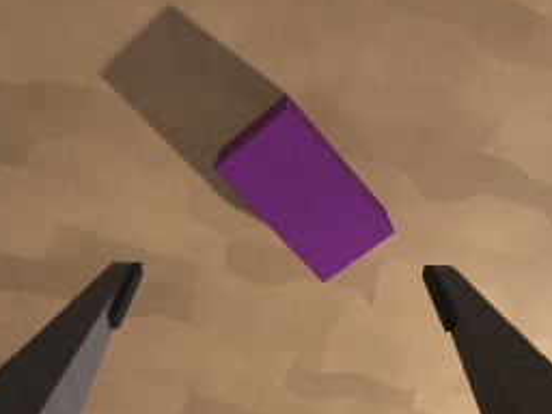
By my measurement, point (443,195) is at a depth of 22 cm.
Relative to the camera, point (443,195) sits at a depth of 22 cm.
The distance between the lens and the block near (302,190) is 19.5 cm.
